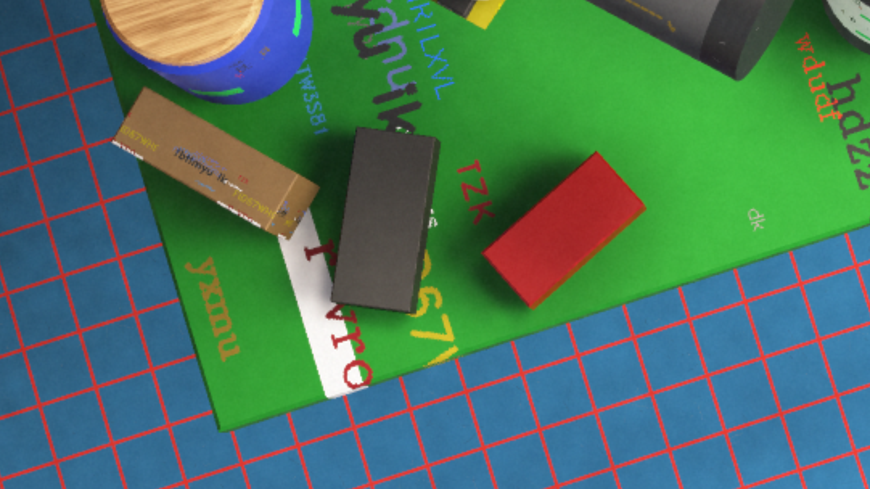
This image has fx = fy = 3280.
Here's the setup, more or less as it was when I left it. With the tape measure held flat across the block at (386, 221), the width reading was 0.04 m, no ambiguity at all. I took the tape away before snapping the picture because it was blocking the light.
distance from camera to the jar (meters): 1.4
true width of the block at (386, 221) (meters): 0.04
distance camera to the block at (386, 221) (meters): 1.51
